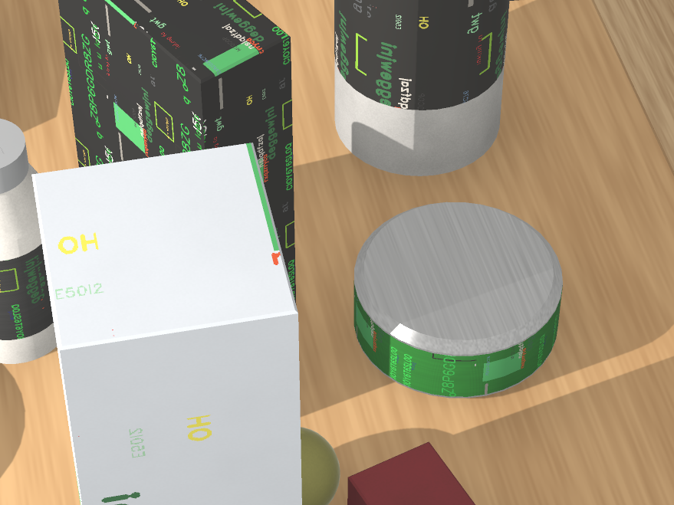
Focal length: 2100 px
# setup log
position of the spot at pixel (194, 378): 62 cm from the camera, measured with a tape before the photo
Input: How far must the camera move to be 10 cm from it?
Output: 52 cm
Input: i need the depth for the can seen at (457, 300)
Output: 84.5 cm
